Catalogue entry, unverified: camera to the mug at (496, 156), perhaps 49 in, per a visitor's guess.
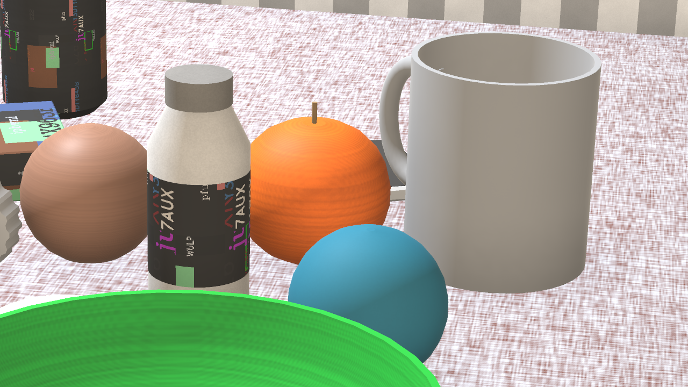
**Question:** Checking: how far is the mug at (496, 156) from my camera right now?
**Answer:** 33 in.

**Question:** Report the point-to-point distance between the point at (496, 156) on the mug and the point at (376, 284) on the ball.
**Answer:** 5 in.

